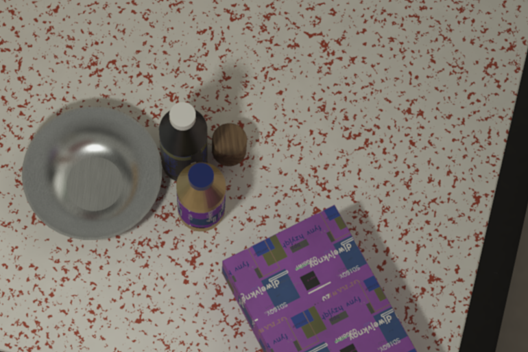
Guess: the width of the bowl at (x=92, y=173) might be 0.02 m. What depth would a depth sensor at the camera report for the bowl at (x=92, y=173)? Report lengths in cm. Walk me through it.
Physical span ≈ 17.0 cm
Edges: (22, 173), (161, 173)
Span in the image = 161 - 22 = 139 px
Focal length ≈ 1540 px
Depth = focal length × physical span / span in the image = 1540 × 17.0 / 139 = 188.3 cm
